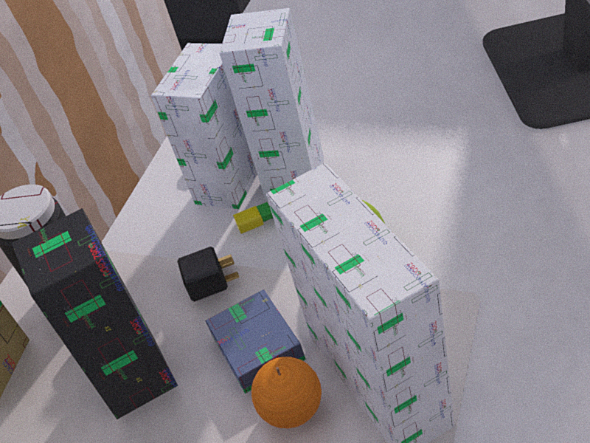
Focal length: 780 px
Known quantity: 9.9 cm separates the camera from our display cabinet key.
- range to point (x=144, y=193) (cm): 101.1
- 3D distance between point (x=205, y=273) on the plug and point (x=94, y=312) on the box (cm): 18
